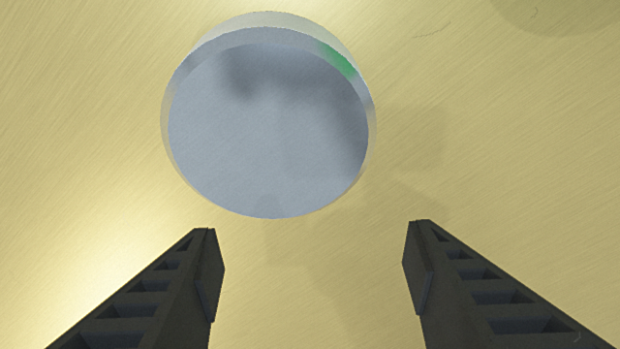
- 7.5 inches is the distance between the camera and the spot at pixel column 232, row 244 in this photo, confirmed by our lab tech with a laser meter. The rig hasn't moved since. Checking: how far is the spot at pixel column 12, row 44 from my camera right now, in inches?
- around 5.1 inches
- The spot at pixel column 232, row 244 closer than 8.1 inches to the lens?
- yep
